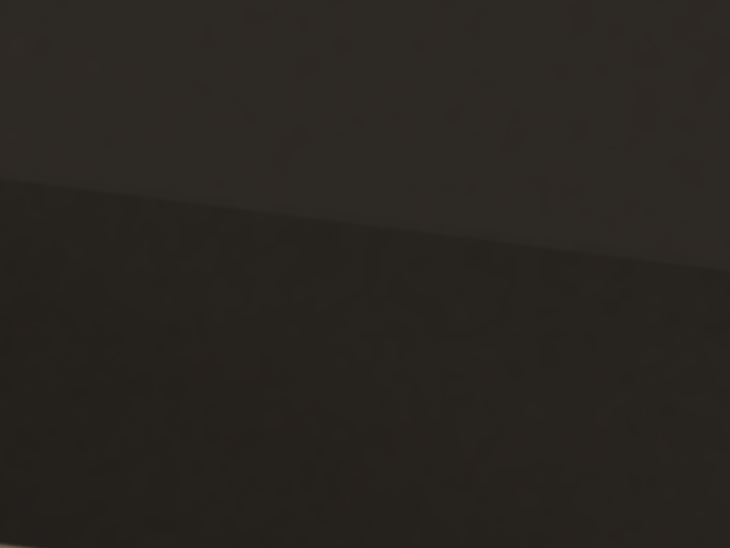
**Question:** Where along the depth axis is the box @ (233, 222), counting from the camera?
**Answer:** about 52.4 cm

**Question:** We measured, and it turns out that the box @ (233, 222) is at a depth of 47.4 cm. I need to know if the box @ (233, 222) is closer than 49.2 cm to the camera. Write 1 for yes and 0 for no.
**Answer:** 1

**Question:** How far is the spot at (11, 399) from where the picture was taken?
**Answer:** about 49.4 cm

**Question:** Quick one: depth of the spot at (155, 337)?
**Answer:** about 48.6 cm

